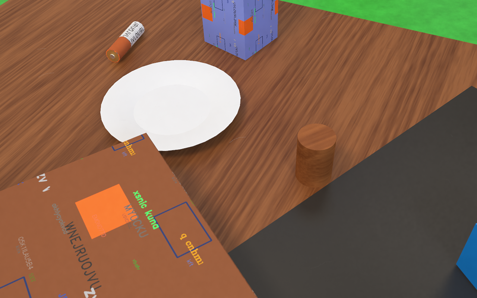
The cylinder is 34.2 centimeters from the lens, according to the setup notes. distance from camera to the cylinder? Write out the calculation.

Depth = 34.2 cm (from the question)
So the depth is 34.2 cm.
